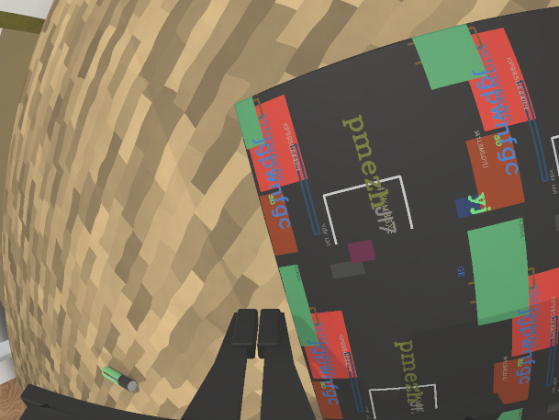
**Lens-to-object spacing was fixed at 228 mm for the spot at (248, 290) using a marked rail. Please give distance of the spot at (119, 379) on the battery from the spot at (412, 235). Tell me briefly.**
It comes to 389 mm.

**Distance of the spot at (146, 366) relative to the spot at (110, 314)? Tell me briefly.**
74 mm

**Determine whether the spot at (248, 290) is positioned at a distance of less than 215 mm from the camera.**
No

